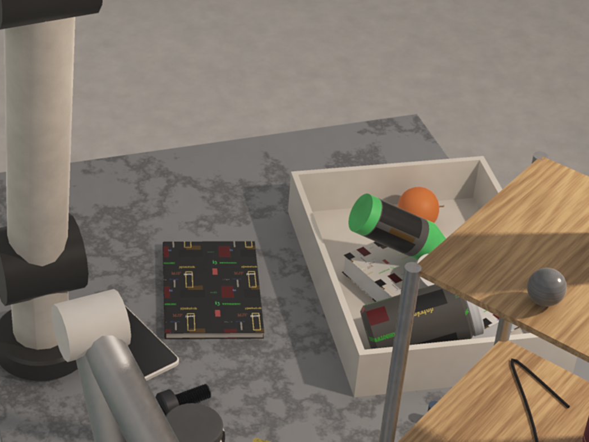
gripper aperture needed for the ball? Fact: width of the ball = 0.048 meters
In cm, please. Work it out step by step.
True size = 4.8 cm (given)
Answer: 4.8 cm
